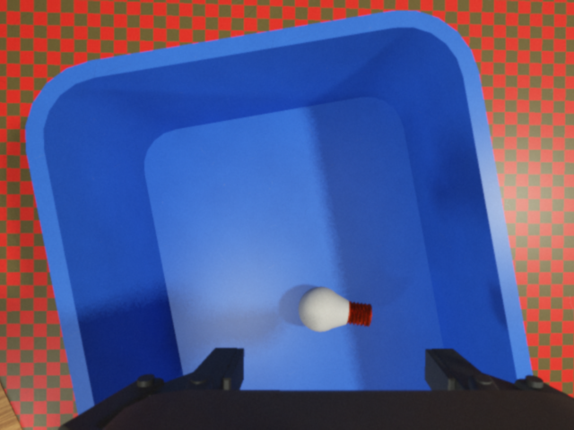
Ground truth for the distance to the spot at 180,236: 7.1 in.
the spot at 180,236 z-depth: 7.1 in
